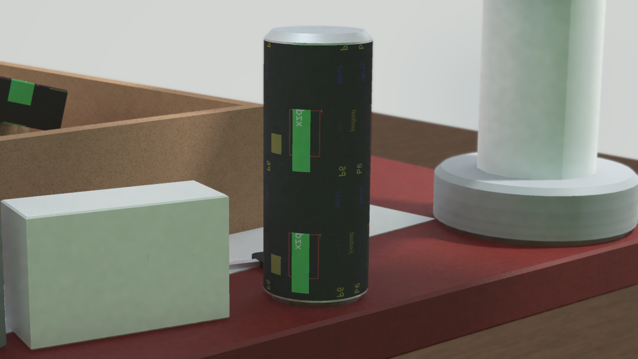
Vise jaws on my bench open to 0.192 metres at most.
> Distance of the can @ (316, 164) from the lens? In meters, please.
~0.586 metres
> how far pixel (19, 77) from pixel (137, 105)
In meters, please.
~0.146 metres
